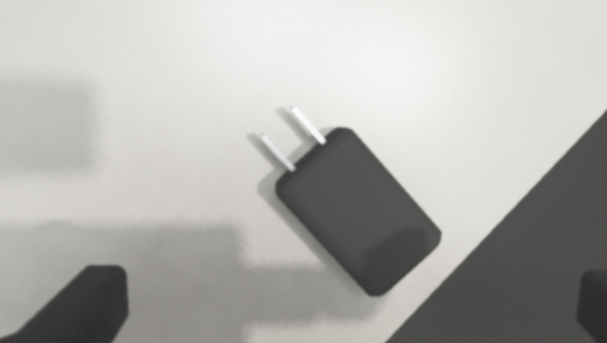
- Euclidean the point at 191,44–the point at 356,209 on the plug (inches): 3
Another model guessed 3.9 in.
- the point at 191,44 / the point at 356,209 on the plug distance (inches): 3
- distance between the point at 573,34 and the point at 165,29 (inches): 5.4
